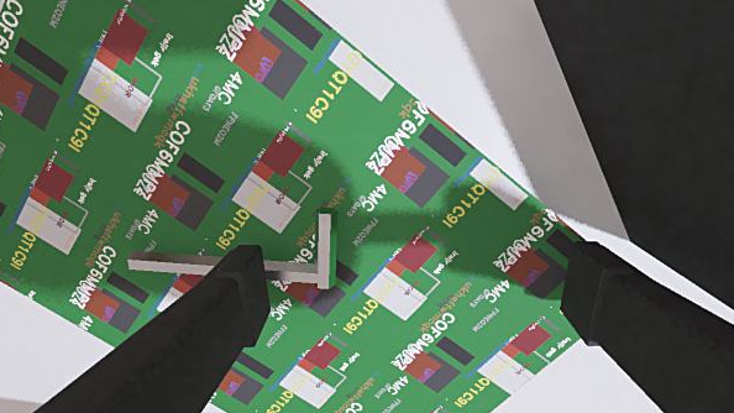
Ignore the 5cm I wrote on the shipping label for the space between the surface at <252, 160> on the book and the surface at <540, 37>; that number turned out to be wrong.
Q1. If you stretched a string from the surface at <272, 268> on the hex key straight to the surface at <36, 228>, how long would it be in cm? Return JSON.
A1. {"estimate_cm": 8.2}

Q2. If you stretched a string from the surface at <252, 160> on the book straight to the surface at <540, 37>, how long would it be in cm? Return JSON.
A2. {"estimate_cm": 9.6}

